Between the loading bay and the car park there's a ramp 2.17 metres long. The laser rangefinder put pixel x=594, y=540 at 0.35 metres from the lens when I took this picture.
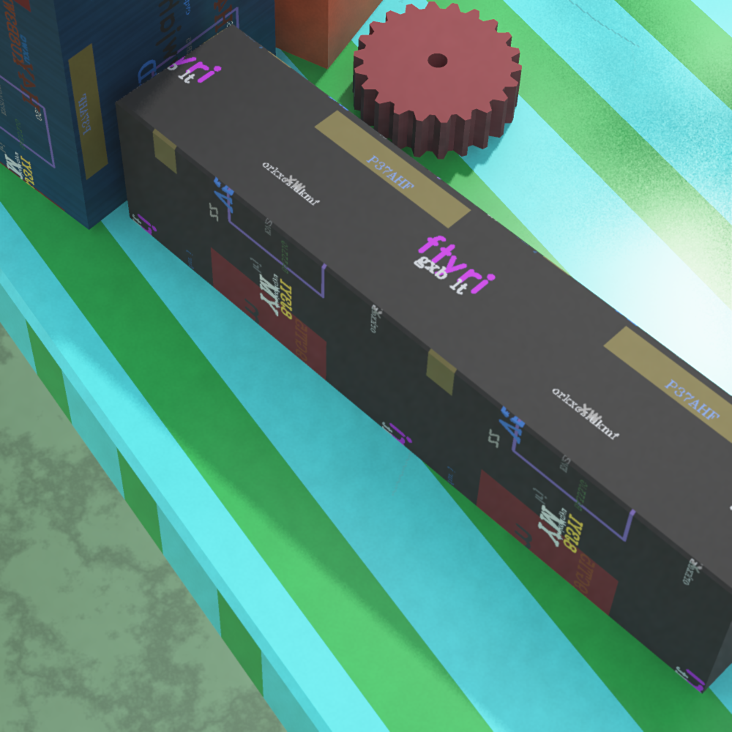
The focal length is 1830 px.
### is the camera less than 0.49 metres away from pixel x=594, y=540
yes

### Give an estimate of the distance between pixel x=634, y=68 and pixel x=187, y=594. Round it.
0.82 metres

